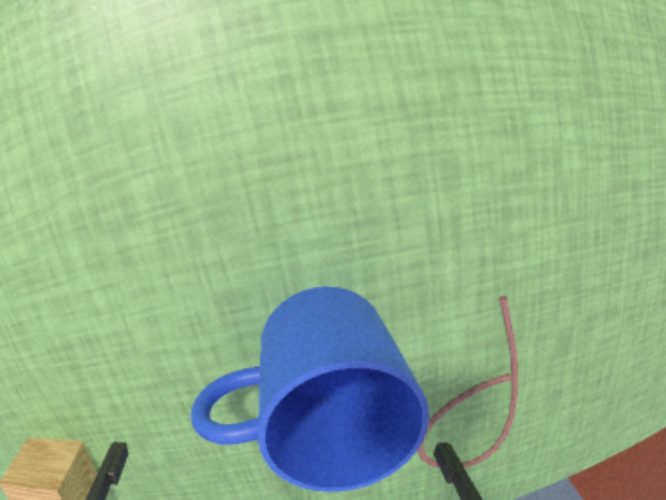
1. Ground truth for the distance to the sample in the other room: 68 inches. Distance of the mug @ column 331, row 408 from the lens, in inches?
8.8 inches
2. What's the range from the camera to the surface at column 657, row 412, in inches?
12.5 inches
